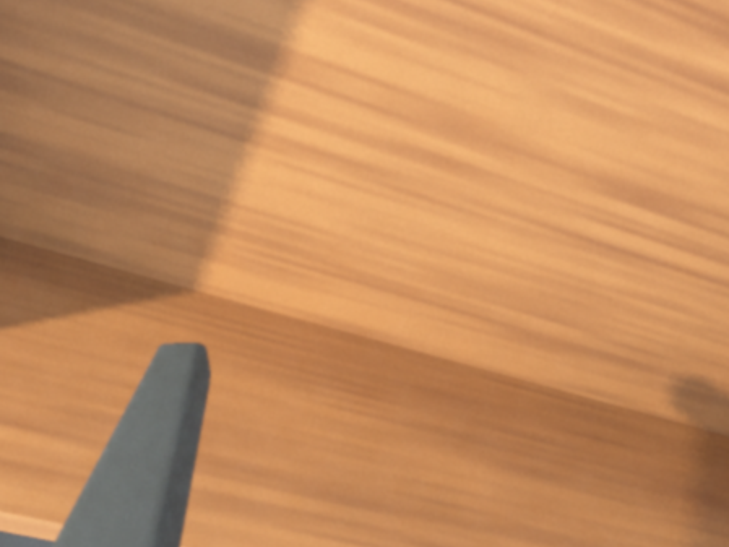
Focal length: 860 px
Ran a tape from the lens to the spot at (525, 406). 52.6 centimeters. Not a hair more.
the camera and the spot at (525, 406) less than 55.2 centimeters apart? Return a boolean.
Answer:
True
